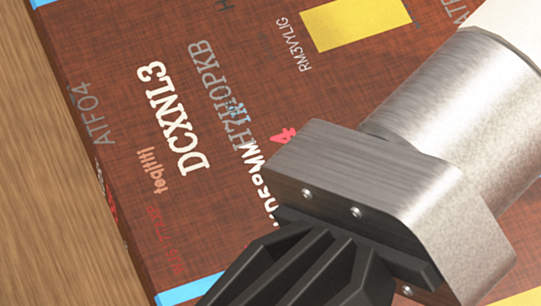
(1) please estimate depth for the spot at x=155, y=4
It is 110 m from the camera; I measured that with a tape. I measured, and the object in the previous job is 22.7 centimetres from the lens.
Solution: Roughly 110.6 centimetres. The 110 m figure must have the wrong number or unit.
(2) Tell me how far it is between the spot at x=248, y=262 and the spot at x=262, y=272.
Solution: Roughly 0.8 centimetres
